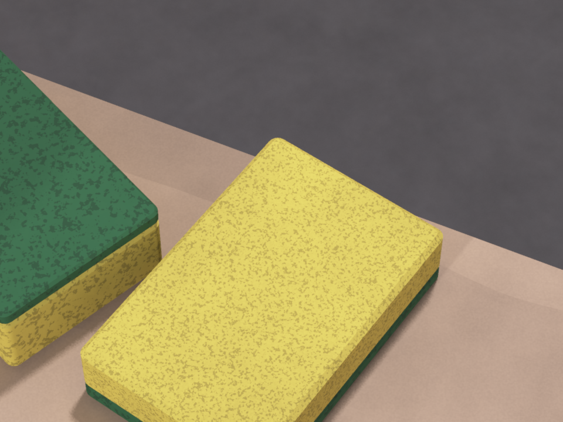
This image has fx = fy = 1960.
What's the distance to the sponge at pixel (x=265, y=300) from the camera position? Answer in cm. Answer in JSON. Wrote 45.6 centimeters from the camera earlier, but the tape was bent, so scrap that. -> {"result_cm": 62.8}
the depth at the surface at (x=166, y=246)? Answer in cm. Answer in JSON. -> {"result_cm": 67.1}
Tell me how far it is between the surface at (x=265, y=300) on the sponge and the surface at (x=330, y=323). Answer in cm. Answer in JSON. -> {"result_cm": 2.2}
